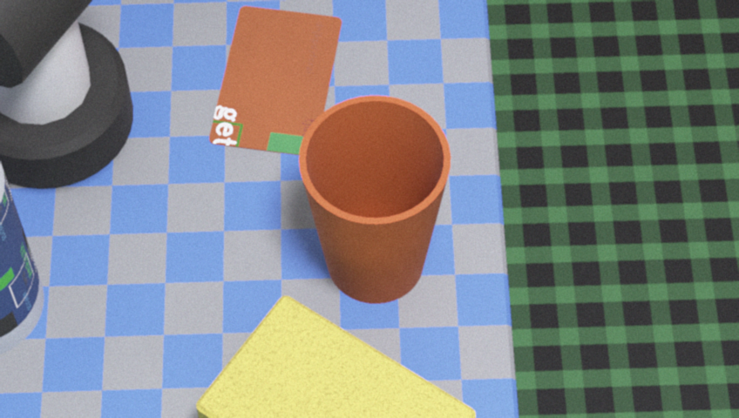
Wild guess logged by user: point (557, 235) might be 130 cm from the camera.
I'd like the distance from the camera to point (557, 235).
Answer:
About 162 cm
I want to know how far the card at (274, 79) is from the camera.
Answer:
About 92.8 cm
